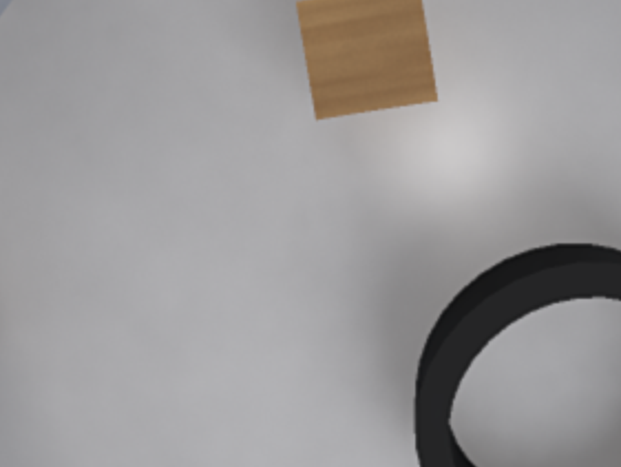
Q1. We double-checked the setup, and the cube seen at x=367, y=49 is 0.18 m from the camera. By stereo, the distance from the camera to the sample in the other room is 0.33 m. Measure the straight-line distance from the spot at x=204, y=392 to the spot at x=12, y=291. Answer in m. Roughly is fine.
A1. Straight line: 0.09 m.

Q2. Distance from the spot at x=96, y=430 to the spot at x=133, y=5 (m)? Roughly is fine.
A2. I get 0.16 m.

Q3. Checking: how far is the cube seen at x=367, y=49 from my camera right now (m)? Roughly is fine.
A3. 0.18 m from the camera.

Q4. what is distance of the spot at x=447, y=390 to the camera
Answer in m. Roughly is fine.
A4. Depth: 0.2 m.

